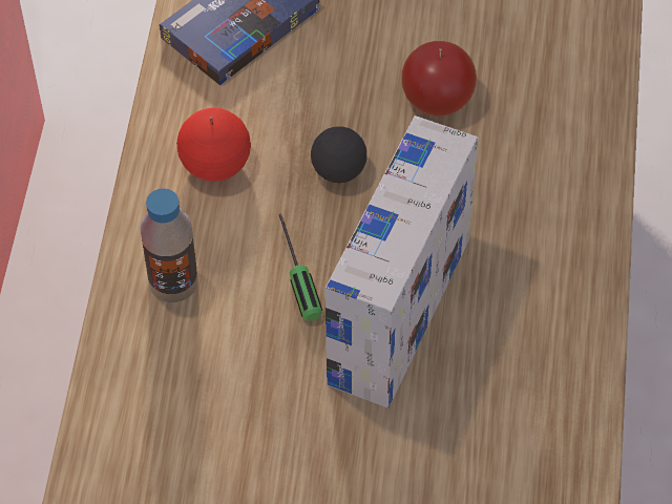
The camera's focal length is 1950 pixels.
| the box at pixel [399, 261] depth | 171 cm |
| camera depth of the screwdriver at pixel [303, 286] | 188 cm |
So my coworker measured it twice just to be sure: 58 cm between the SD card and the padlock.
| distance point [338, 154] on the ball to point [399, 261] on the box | 25 cm |
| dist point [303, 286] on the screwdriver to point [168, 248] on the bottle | 14 cm |
